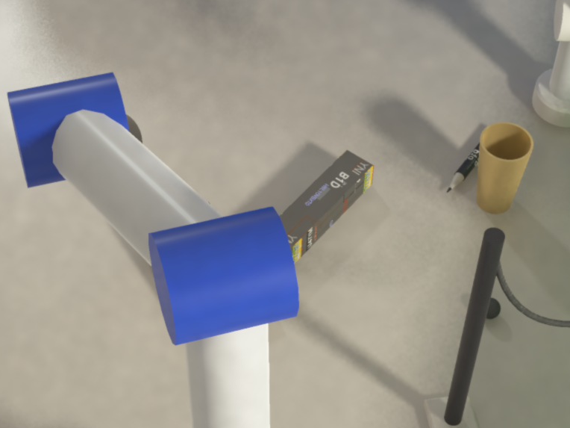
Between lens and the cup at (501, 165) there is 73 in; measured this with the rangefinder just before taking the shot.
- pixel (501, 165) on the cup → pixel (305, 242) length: 11 in
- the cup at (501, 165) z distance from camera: 73 in
